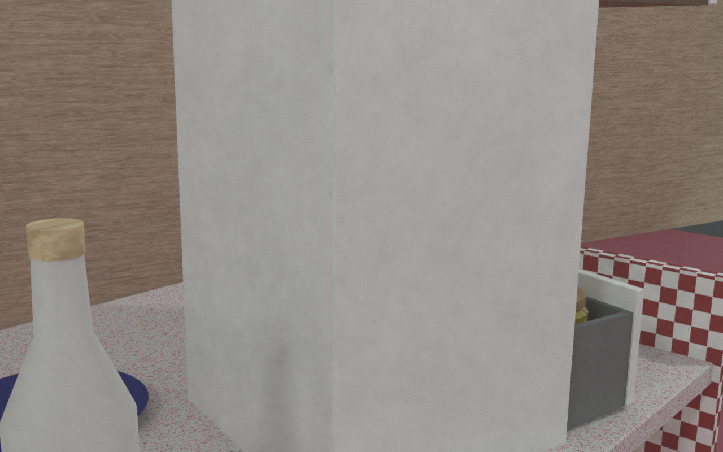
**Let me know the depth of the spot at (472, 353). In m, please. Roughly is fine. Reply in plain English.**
Roughly 0.73 m from the viewpoint.

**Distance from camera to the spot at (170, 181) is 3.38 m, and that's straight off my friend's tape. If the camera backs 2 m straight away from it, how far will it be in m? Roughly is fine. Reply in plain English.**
It works out to 5.38 m.

